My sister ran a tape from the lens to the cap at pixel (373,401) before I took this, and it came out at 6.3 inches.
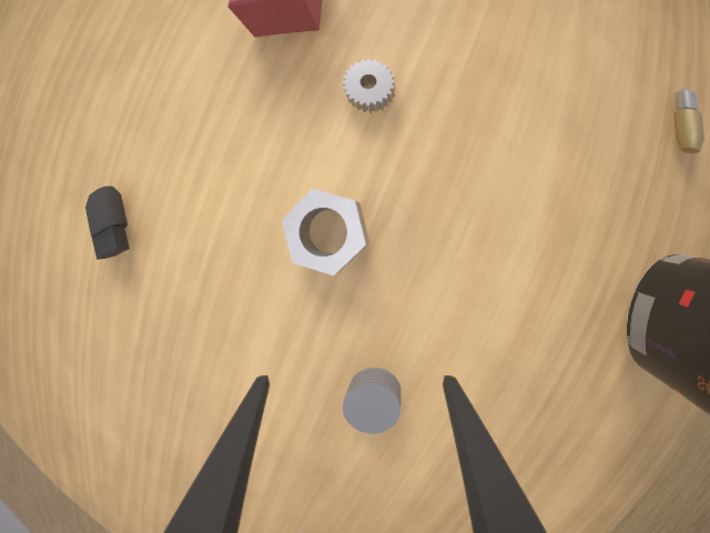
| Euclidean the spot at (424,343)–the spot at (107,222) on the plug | 7.7 inches |
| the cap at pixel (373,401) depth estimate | 6.3 inches |
